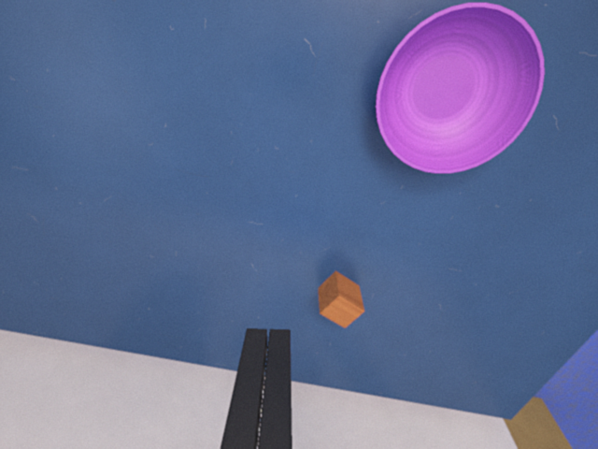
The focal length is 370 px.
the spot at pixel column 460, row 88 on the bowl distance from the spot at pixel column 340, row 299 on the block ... 26.3 cm
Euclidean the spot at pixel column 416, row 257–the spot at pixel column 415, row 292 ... 5.9 cm
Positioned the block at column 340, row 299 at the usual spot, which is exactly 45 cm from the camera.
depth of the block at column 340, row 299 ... 45 cm
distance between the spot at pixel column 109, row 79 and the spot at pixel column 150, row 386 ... 44 cm
